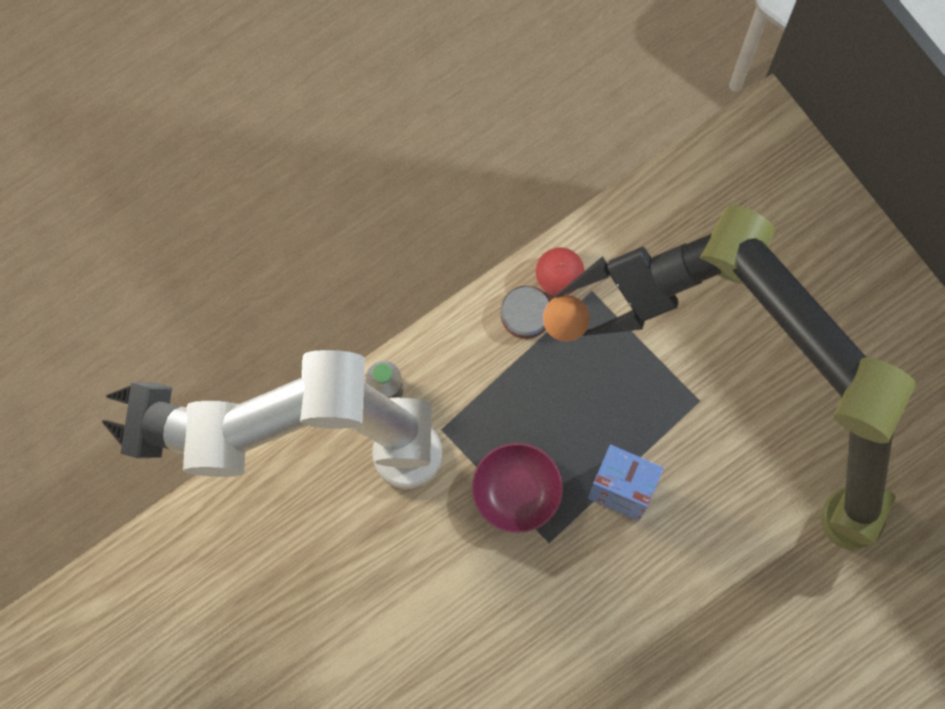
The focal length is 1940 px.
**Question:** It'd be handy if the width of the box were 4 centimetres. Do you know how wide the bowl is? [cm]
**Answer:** Looks like 14 centimetres.

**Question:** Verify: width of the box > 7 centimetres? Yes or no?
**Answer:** yes

